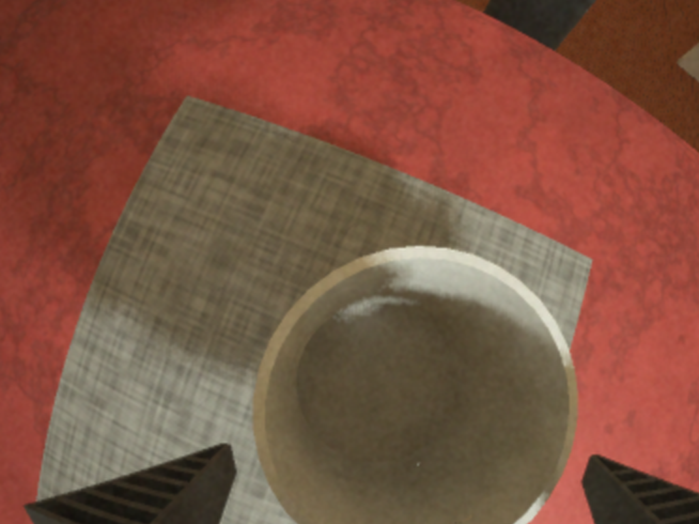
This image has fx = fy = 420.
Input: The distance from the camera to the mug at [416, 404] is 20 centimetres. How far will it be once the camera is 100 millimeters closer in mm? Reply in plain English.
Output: That would be 100 millimeters.
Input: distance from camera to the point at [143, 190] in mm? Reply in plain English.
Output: The depth is 219 millimeters.
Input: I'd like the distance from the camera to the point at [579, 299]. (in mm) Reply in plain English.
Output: 220 millimeters.
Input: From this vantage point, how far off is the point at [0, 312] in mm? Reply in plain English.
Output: Depth: 200 millimeters.
